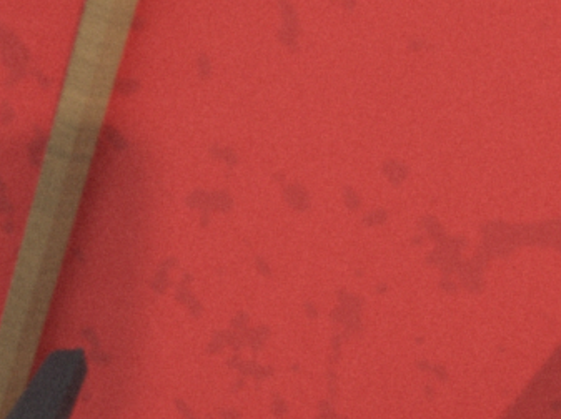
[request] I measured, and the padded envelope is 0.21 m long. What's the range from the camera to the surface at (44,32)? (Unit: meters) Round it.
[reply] 0.14
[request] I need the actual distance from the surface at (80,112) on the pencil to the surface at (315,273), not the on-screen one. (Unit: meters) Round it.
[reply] 0.05
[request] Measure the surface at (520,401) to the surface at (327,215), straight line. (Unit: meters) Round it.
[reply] 0.04
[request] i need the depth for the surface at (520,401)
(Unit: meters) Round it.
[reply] 0.14
